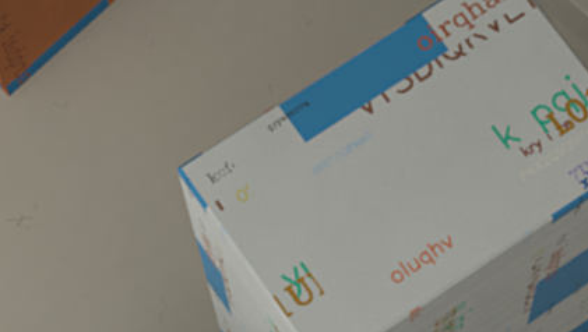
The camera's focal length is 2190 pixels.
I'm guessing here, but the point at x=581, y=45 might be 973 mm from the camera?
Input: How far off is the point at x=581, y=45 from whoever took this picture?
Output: 728 mm
